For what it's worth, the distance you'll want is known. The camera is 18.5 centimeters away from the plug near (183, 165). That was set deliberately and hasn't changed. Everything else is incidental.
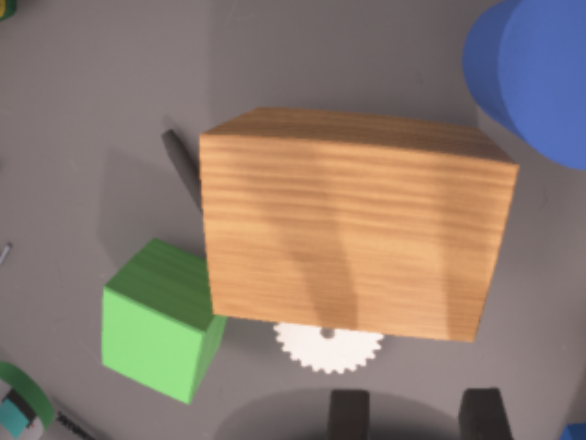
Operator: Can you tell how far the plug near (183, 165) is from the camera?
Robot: 18.5 centimeters
